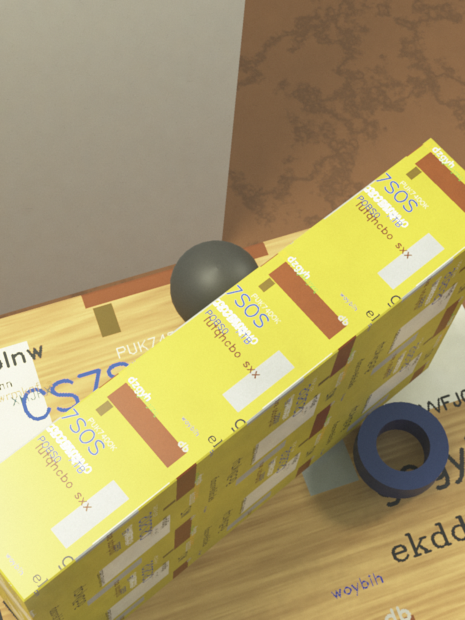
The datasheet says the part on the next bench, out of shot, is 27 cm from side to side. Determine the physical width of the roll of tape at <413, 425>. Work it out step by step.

Depth: about 73.8 cm
Edges: (362, 424), (438, 475)
Size in pixels = sqrt((438 - 362)^2 + (475 - 424)^2) = 92 px
Focal length: about 1260 px
Real size = depth * size in pixels / focal length = 73.8 * 92 / 1260 = 5.4 cm
